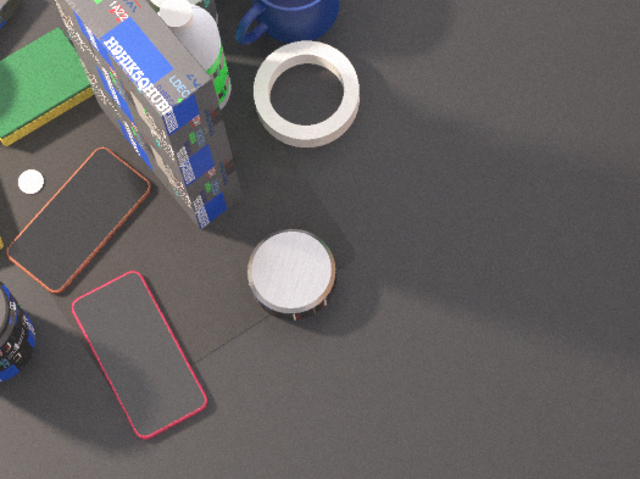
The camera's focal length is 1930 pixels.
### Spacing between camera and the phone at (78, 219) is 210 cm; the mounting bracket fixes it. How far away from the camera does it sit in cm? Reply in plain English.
That's 210 cm.

